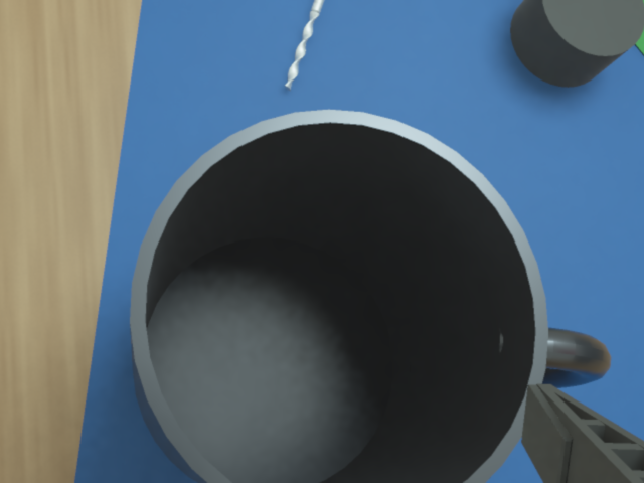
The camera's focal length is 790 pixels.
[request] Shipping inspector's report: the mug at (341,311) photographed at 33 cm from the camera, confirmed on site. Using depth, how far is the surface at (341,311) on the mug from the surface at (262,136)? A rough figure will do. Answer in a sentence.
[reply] The direct distance between the surface at (341,311) on the mug and the surface at (262,136) works out to 14 cm.
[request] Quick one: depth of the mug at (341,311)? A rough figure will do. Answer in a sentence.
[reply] The camera is separated from the mug at (341,311) by 33 cm.
